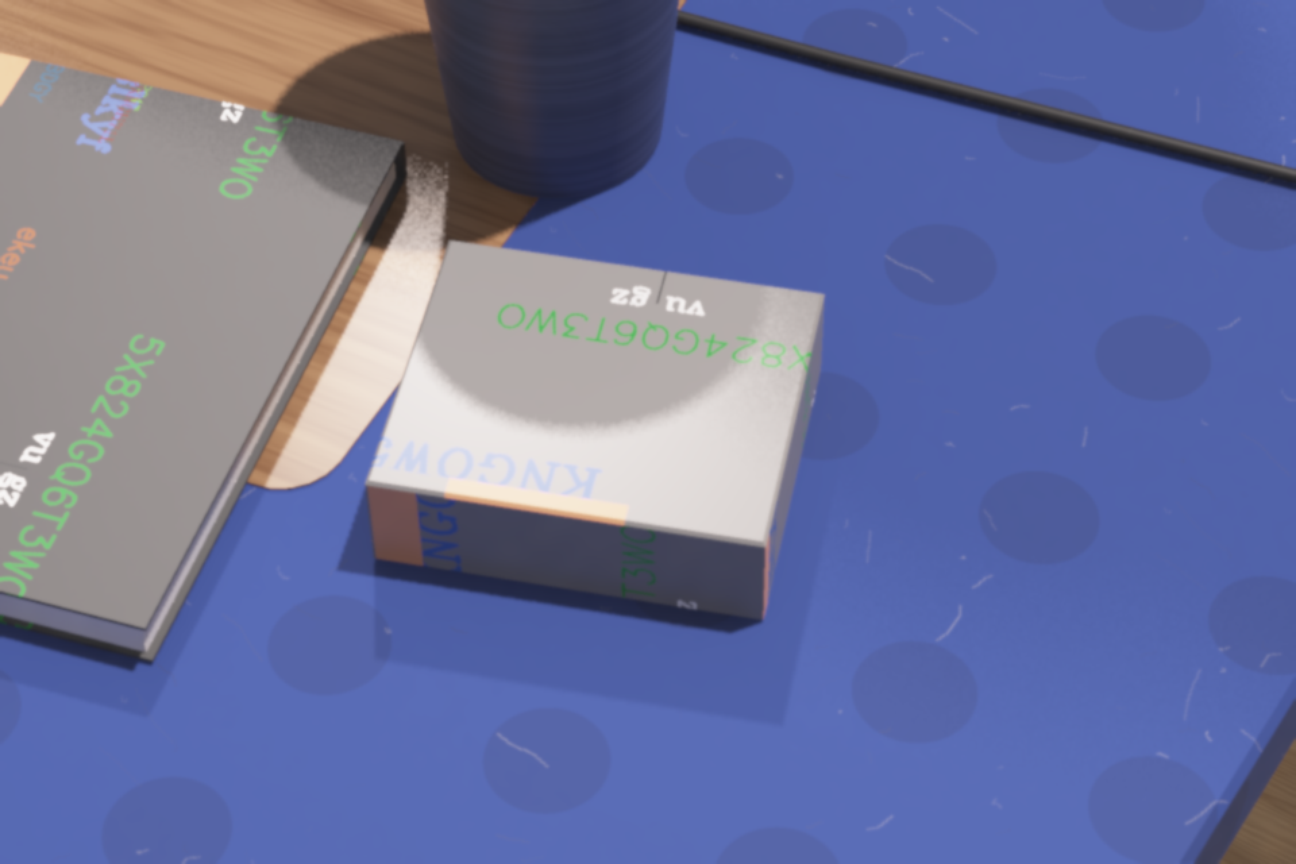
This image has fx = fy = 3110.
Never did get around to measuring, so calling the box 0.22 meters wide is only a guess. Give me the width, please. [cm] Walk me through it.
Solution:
Distance ≈ 66.1 cm
Opposite edges: (397, 394), (799, 458)
Size in pixels = √((799 - 397)² + (458 - 394)²) = 407 px
True size = distance · size in pixels / focal length = 66.1 · 407 / 3110 = 8.7 cm
